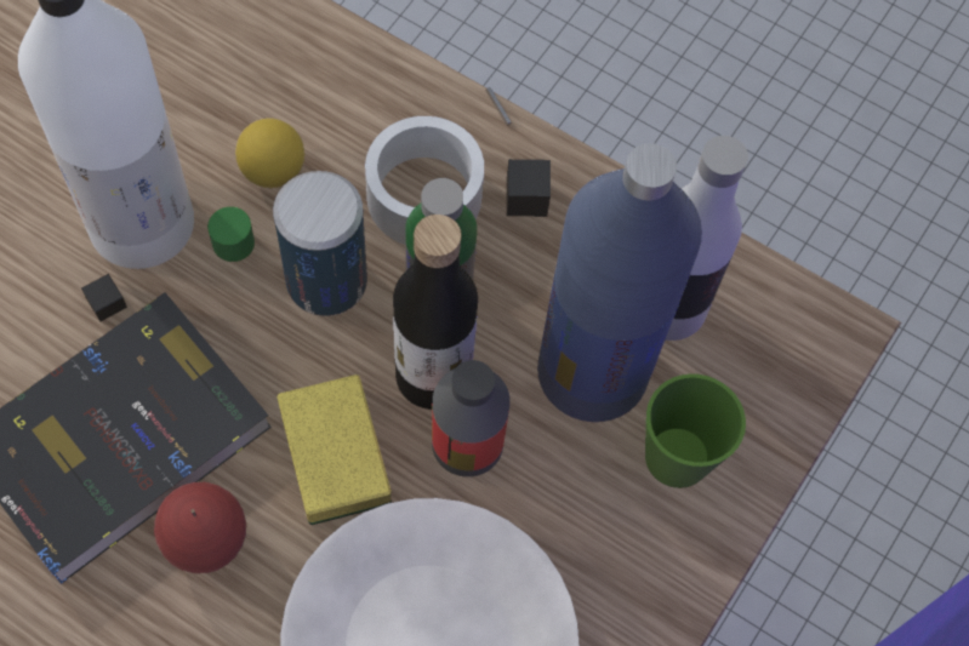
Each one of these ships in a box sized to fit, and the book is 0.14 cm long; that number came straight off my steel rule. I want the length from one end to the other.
About 19.6 cm, going by the photo. Is 0.14 cm a typo?
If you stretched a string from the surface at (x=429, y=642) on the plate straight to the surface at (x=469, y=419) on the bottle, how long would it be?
approximately 17 cm
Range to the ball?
approximately 118.2 cm
